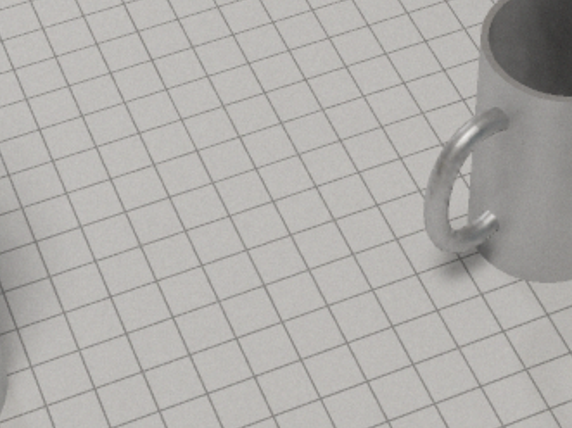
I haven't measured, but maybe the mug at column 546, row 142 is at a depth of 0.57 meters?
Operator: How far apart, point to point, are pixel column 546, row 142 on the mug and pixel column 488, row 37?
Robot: My estimate is 0.047 meters.
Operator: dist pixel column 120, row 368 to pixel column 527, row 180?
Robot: approx 0.184 meters
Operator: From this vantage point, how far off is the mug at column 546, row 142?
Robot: Close to 0.666 meters.
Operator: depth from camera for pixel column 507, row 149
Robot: I'd say 0.681 meters.
